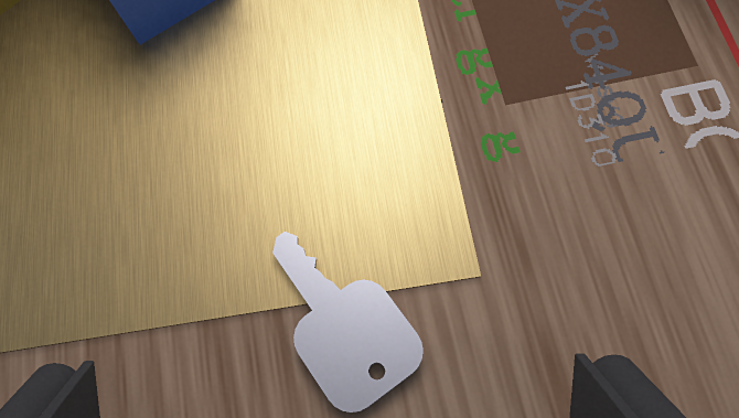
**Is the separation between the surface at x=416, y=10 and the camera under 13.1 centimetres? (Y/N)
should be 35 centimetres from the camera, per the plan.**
N

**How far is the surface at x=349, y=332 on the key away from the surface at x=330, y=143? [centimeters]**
5.3 centimetres

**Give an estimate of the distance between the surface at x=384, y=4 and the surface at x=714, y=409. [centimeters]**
13.7 centimetres

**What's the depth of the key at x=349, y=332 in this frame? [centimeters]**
15.1 centimetres

